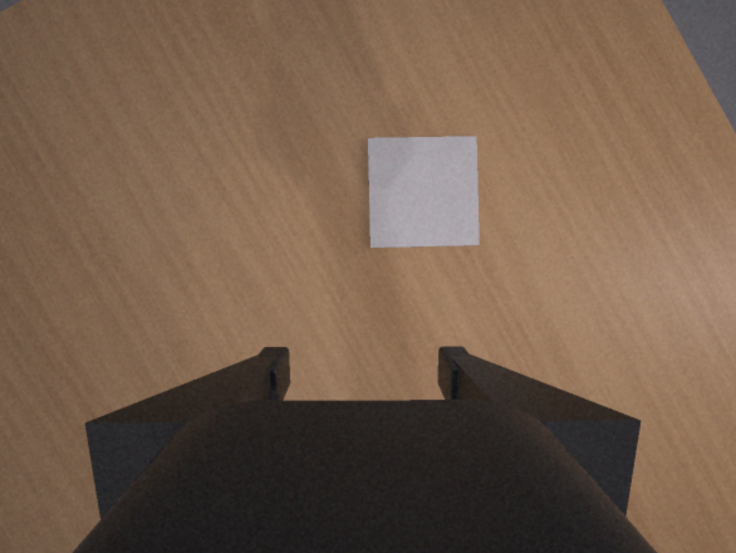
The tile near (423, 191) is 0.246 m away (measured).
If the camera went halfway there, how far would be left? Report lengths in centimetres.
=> 12.3 centimeters
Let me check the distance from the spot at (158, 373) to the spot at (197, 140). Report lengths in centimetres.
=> Approx. 17.6 centimeters
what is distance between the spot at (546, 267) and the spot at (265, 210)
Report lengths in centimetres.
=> Approx. 21.6 centimeters
